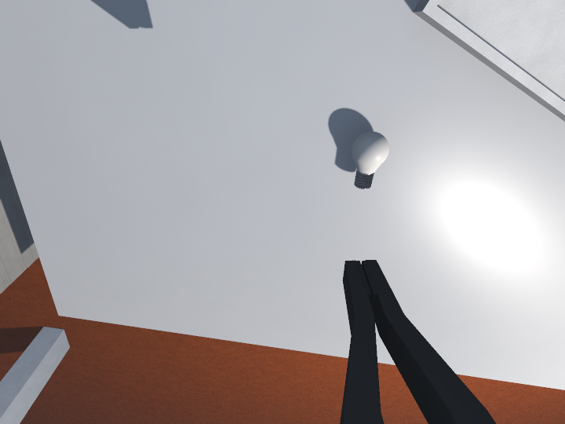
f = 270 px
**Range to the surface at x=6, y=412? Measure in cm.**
138

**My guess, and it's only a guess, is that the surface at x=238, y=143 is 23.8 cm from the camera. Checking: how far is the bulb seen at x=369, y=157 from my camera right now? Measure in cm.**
19.7

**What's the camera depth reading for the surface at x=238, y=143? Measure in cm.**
21.8

